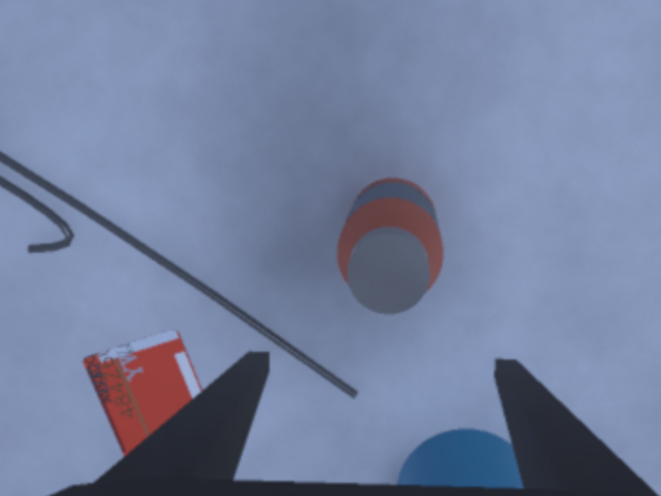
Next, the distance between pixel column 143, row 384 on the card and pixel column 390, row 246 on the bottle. Looks like 0.191 m.
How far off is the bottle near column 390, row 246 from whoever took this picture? Approximately 0.253 m.
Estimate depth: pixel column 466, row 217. Somewhere near 0.345 m.
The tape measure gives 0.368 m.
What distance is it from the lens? That's 0.368 m.
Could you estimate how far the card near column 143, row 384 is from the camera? It's 0.409 m away.
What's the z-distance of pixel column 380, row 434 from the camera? The camera is 0.402 m from pixel column 380, row 434.
